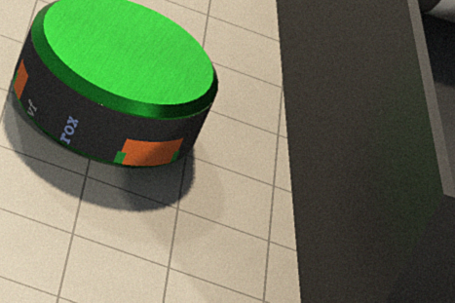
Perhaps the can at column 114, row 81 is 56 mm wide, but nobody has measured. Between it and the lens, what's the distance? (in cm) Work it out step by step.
Physical size ~ 8.4 cm
Endpoints: (24, 43), (205, 120)
Size in pixels = sqrt((205 - 24)**2 + (120 - 43)**2) = 197 px
Focal length ~ 2020 px
Distance from the camera = focal length * physical size / size in pixels = 2020 * 8.4 / 197 = 86.1 cm
